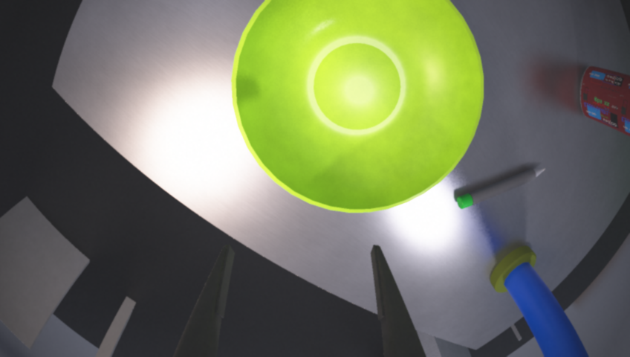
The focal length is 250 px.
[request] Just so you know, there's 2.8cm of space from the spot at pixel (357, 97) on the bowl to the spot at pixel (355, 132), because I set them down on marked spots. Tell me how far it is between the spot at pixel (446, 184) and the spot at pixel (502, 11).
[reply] 18.6cm
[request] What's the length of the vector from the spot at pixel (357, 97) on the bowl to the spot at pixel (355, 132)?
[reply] 2.8cm
